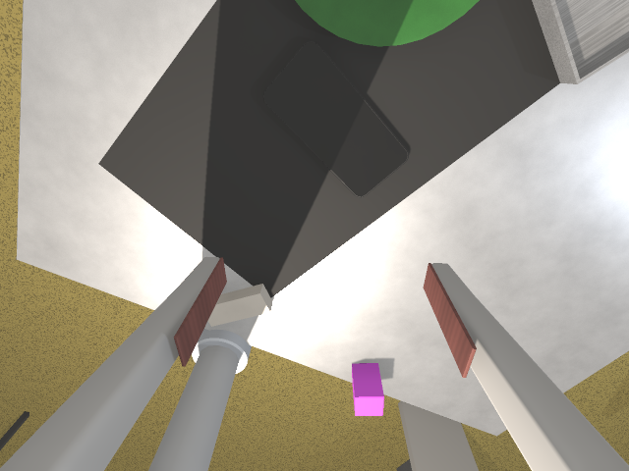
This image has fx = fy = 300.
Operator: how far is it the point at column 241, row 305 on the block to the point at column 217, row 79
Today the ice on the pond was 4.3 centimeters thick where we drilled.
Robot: 28.4 centimeters
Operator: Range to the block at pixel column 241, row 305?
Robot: 42.8 centimeters
